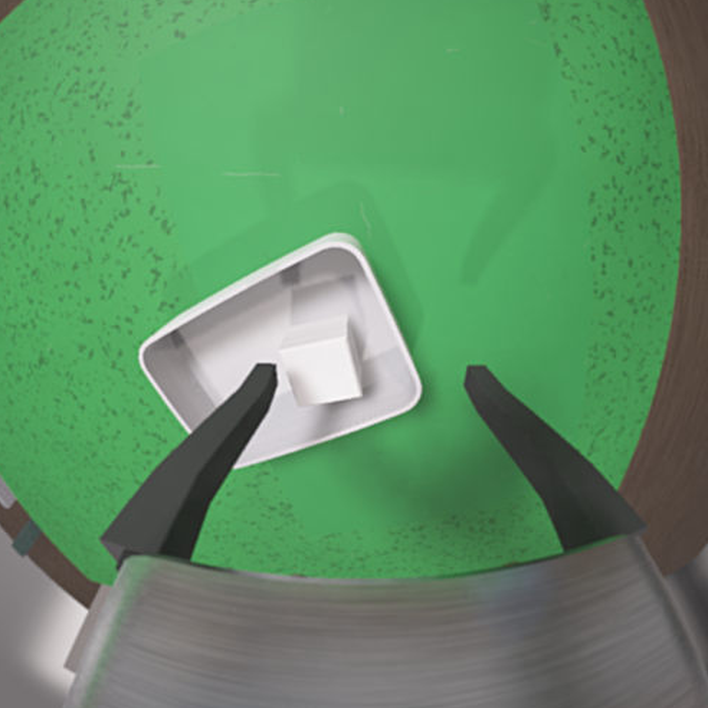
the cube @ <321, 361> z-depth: 153 millimetres
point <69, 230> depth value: 154 millimetres
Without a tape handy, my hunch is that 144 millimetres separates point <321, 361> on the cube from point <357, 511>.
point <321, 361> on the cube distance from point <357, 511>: 155 millimetres
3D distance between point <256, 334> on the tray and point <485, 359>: 131 millimetres
